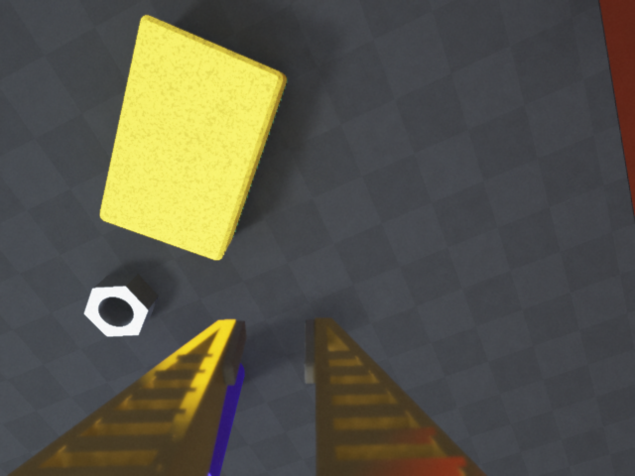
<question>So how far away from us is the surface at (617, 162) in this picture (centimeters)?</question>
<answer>21.1 cm.</answer>
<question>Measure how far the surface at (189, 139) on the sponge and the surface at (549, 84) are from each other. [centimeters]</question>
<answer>18 cm.</answer>
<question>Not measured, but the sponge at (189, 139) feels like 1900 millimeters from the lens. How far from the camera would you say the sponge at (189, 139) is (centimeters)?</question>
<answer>17.3 cm.</answer>
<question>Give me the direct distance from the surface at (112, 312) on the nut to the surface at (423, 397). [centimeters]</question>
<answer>21.1 cm.</answer>
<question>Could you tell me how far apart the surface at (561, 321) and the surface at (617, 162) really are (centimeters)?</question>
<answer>10.2 cm.</answer>
